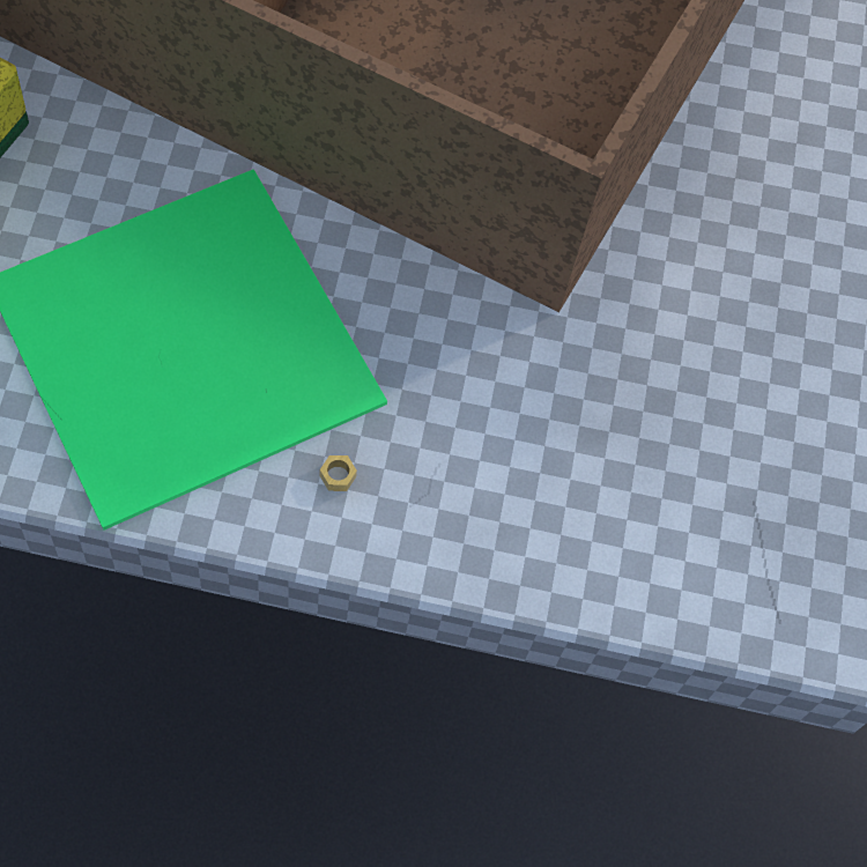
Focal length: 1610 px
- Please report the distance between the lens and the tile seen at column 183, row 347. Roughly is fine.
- Approx. 50 cm.
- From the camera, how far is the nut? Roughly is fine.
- Approx. 49 cm.
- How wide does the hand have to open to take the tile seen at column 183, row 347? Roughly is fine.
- Approx. 9 cm.
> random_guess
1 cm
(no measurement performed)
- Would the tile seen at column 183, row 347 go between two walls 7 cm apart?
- No.
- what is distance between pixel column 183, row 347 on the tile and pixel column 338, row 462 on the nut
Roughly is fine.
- Approx. 6 cm.
